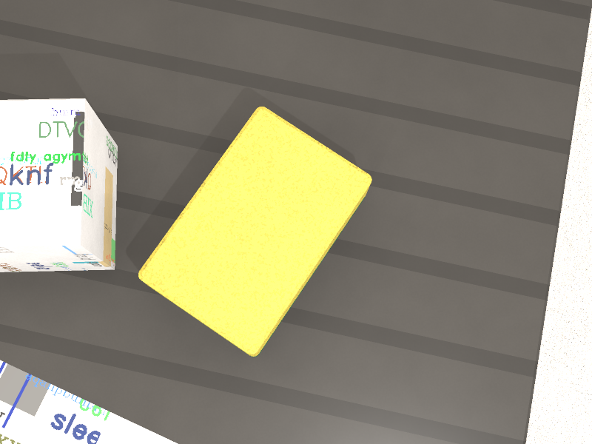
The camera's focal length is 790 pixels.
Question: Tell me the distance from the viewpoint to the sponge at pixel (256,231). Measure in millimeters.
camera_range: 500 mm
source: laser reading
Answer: 500 mm.

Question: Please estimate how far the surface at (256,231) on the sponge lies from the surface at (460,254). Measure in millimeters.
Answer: 146 mm.

